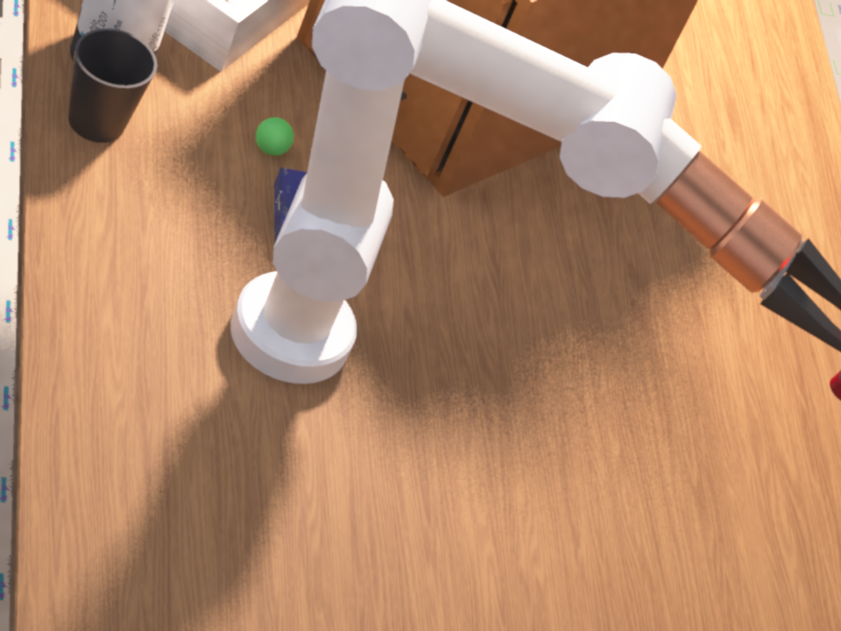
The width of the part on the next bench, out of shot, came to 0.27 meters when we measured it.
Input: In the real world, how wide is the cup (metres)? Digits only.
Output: 0.07
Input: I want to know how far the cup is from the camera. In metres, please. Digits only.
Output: 2.7
